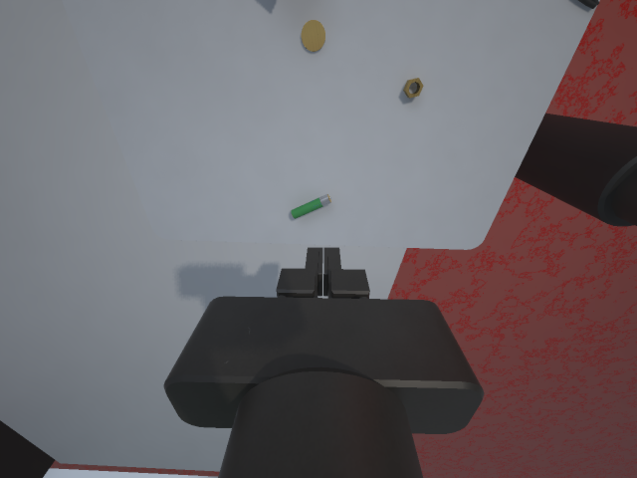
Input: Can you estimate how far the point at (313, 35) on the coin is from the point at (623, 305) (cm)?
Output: 208.7
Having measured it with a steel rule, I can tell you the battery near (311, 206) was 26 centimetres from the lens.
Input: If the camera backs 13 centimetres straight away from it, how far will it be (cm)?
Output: 39
